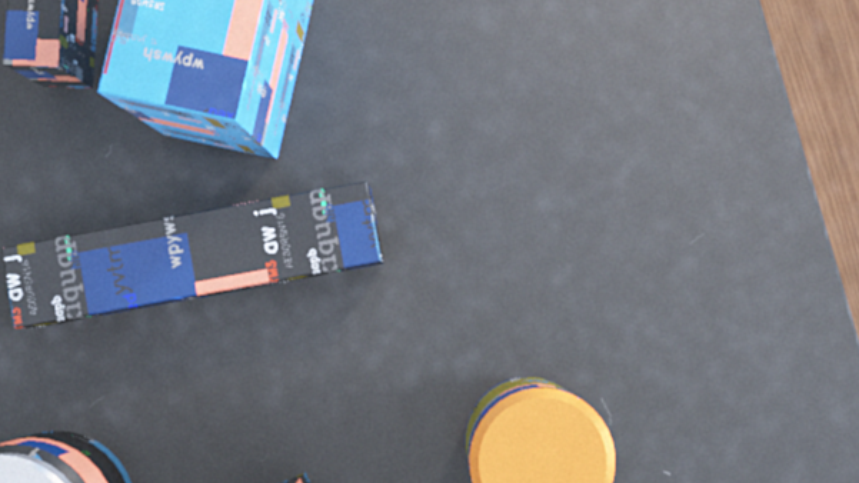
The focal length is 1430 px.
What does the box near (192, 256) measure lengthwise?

The longest visible dimension of the box near (192, 256) is 192mm.

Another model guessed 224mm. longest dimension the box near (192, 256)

The overall length of the box near (192, 256) works out to 192mm.

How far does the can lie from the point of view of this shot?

The z-distance from the camera to the can is 647mm.

